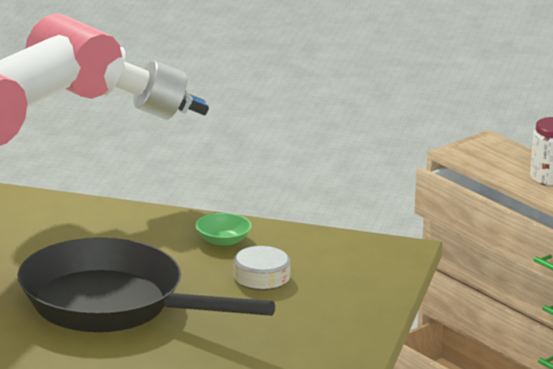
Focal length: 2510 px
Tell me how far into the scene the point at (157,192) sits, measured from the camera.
604 cm.
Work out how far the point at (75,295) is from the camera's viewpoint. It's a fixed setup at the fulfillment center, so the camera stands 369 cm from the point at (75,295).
369 cm.
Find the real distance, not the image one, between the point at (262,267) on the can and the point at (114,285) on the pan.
22 cm.
